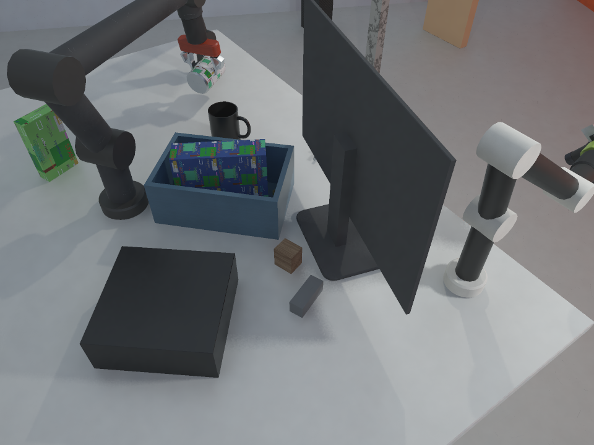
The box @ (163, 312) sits 0.888 m from the camera.
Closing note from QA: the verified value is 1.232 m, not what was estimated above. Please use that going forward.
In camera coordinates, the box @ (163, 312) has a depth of 1.232 m.
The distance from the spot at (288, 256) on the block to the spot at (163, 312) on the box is 0.388 m.
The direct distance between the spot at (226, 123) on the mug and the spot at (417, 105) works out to 2.789 m.
